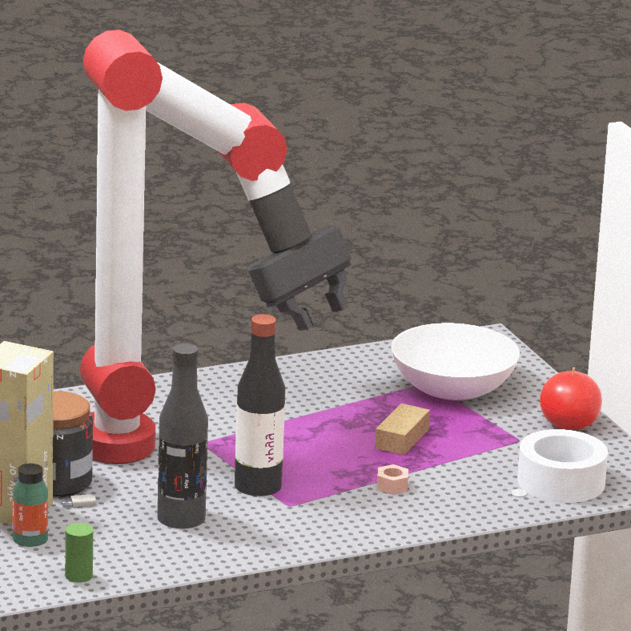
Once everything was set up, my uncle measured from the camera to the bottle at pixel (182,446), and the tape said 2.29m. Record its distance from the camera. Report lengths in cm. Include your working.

Distance from the camera = 229.0 cm (from the question)
There's nothing to calculate: the depth is 229.0 cm.
